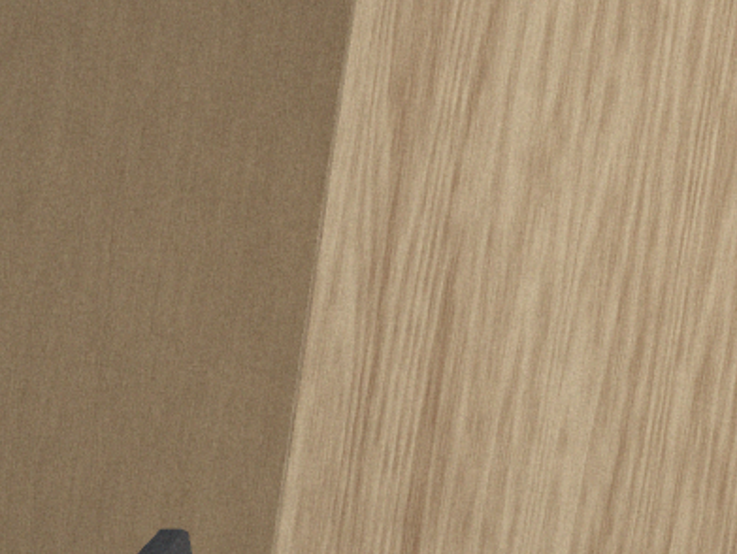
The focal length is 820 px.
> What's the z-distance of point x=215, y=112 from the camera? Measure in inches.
46.5 inches
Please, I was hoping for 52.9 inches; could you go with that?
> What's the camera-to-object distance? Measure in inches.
46.5 inches
